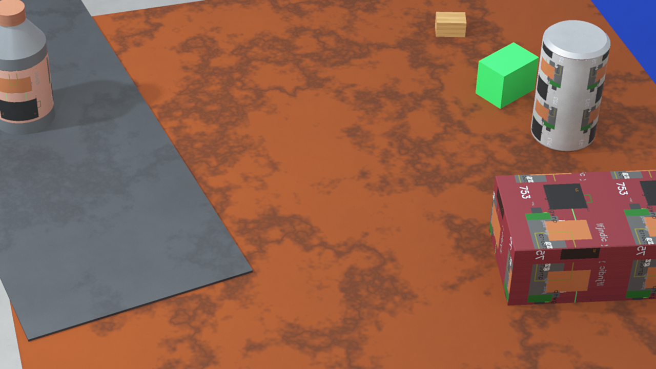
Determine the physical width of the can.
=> Around 0.07 meters.
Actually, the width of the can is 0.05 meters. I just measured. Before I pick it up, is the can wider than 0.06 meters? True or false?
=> False.
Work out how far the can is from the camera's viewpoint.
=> Around 1.13 meters.
